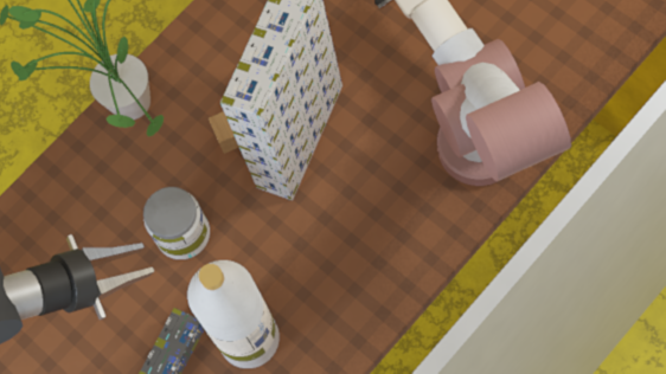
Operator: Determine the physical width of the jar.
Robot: 0.08 m
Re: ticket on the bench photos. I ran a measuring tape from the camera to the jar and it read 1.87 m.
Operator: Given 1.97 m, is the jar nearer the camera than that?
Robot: yes
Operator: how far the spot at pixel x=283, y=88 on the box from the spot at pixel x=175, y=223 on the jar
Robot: 0.26 m
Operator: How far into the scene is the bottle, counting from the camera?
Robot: 1.68 m
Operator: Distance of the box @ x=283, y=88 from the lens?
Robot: 1.75 m
